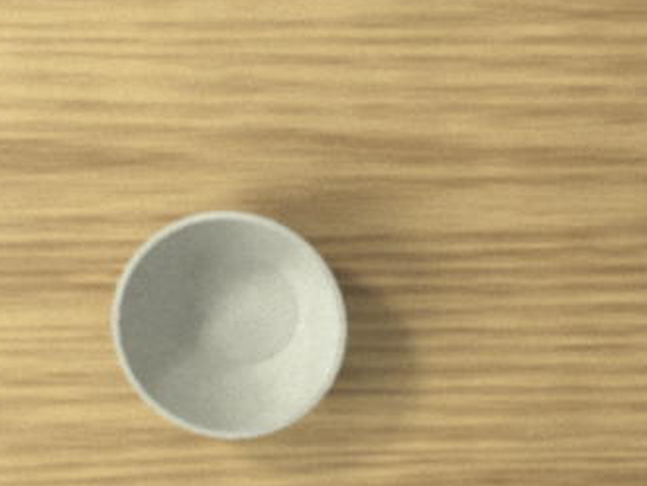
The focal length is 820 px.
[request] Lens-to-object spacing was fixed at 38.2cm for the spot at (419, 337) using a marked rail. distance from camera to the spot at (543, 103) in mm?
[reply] 360 mm
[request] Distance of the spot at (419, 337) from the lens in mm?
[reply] 382 mm
